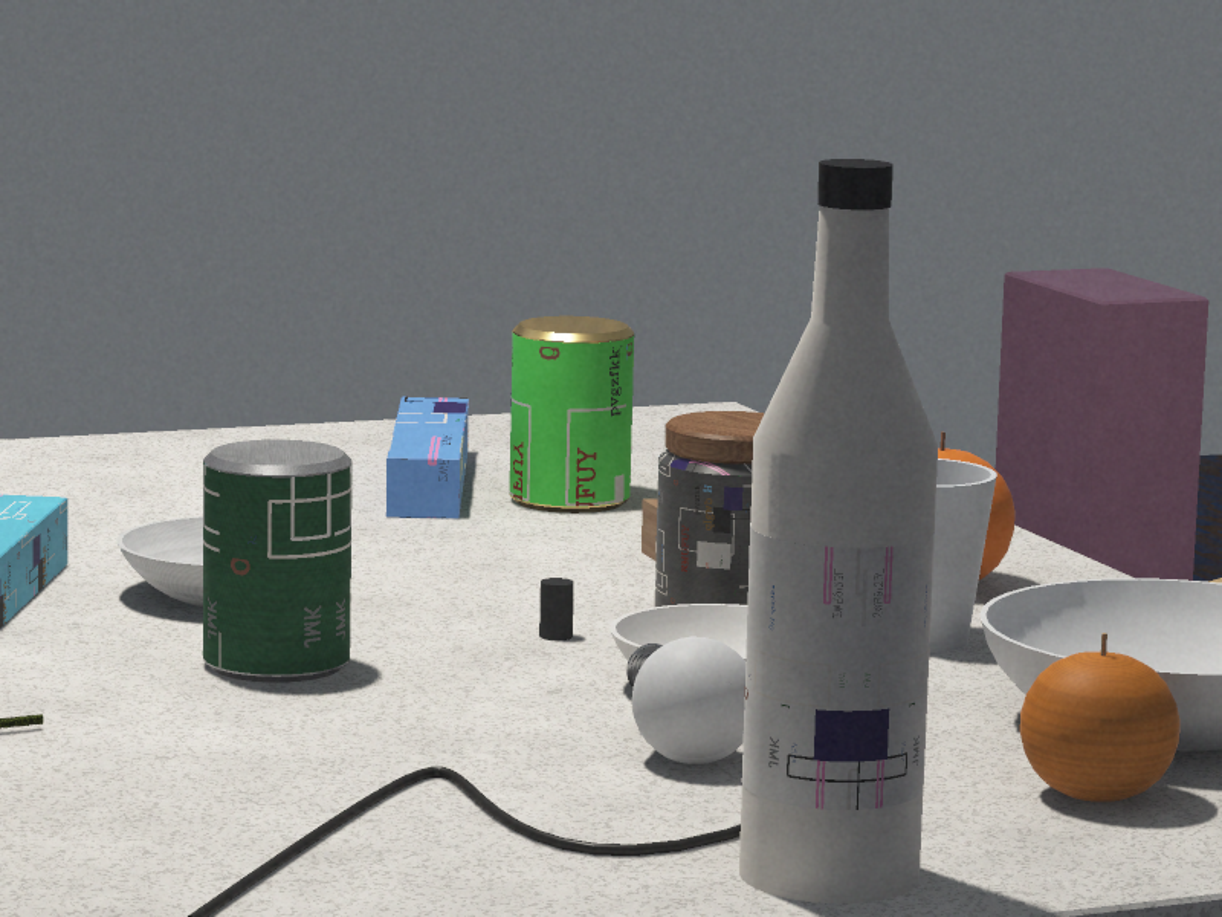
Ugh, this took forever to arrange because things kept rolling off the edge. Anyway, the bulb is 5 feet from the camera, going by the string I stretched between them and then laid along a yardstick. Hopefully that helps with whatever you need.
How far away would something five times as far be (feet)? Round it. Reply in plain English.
That would be 25 feet.
